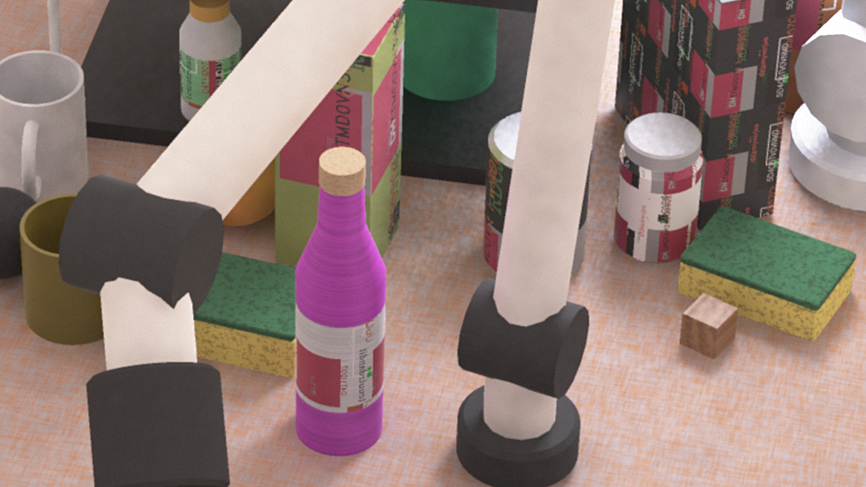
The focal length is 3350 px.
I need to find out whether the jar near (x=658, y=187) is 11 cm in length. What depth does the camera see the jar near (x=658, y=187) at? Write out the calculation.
Physical size ~ 11.0 cm
Edge pixels: (653, 262), (664, 112)
Size in the image = sqrt((664 - 653)**2 + (262 - 112)**2) = 150 px
Distance = focal length * physical size / size in the image = 3350 * 11.0 / 150 = 245.7 cm
